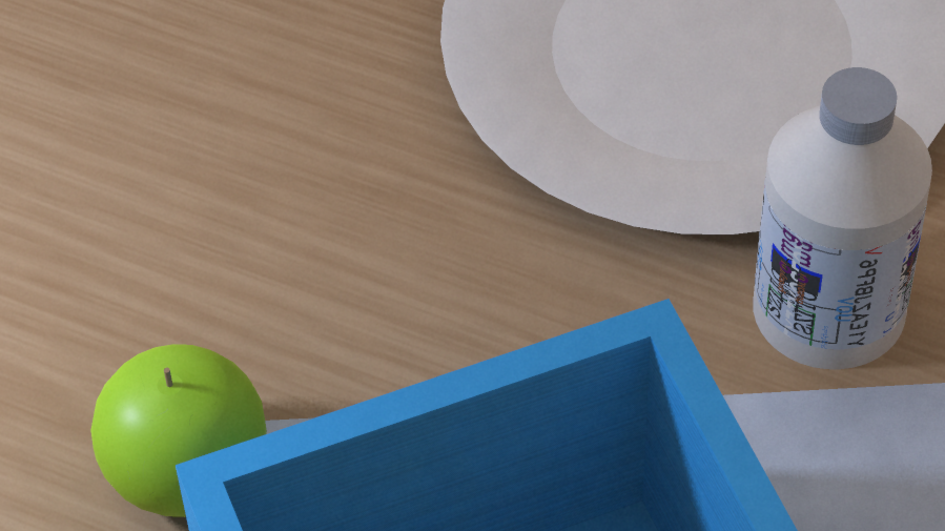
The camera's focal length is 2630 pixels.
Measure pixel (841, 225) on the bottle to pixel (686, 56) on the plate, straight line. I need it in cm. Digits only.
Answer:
20.9
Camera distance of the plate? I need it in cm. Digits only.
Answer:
124.8
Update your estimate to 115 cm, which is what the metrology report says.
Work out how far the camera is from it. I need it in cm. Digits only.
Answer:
115
